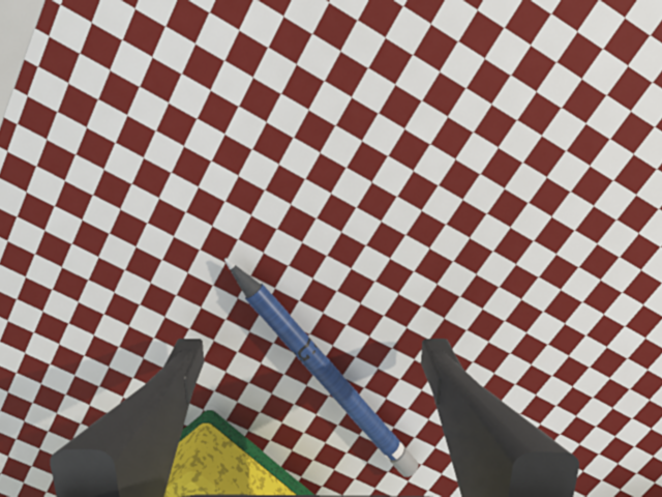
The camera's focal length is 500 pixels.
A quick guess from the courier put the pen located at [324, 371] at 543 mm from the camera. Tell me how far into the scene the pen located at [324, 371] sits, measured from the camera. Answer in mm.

Approx. 159 mm

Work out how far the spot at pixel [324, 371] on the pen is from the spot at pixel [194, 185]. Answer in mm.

Approx. 70 mm

